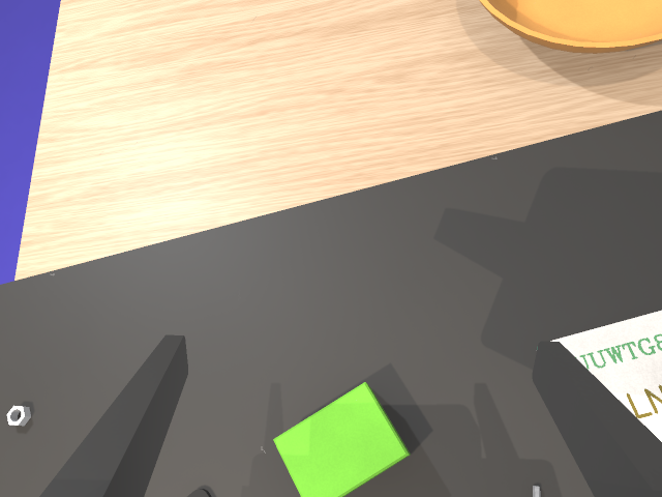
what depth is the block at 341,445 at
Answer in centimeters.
22.3 cm
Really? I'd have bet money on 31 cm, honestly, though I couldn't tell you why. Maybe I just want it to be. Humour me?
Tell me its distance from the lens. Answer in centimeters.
22.3 cm
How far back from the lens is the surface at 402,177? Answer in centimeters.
28.7 cm
